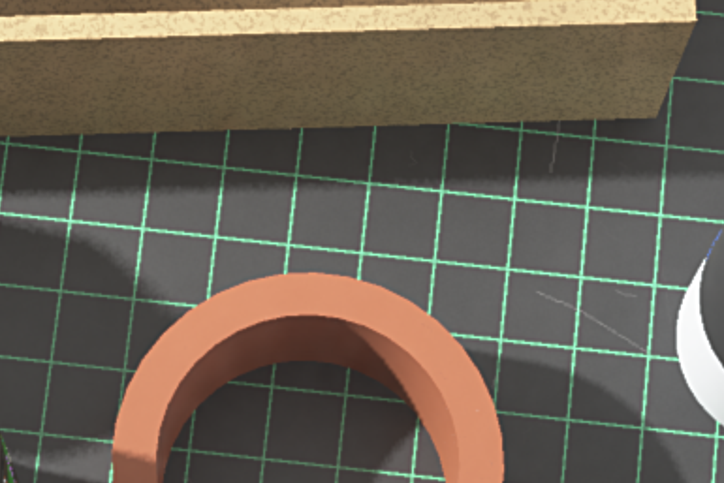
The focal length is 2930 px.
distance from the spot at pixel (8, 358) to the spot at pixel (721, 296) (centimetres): 19.4
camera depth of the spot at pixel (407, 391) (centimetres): 77.3
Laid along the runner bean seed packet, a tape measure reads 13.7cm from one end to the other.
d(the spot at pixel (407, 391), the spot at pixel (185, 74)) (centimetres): 10.2
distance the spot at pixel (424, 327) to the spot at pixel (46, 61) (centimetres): 11.8
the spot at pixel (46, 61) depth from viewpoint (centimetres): 74.5
